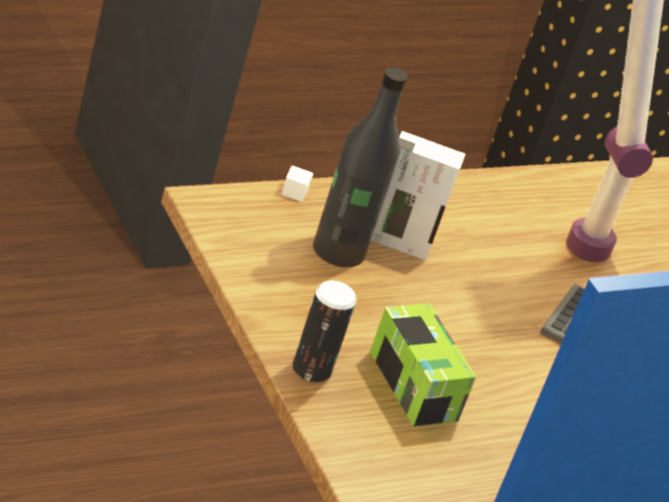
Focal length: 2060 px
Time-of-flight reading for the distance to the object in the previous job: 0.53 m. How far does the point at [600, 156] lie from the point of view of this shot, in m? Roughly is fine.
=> 4.7 m
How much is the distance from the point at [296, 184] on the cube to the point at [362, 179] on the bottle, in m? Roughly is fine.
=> 0.2 m
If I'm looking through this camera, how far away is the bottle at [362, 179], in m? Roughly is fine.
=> 2.8 m
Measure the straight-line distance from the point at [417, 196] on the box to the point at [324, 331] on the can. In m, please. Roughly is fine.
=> 0.3 m
